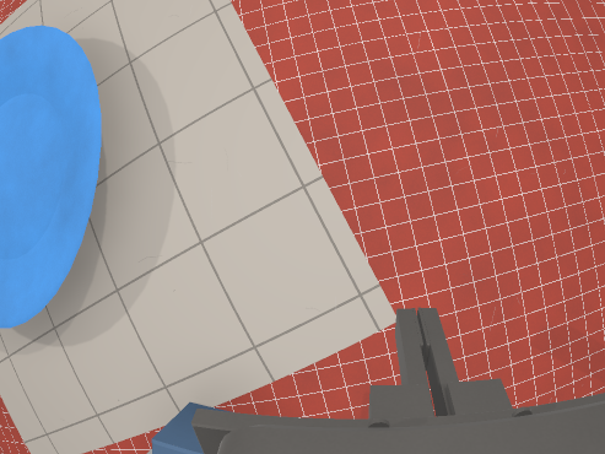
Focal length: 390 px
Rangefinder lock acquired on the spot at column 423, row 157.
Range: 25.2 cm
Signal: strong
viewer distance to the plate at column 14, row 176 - 28.9 cm
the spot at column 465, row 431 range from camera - 9.2 cm
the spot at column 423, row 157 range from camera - 25.2 cm
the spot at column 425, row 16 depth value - 25.6 cm
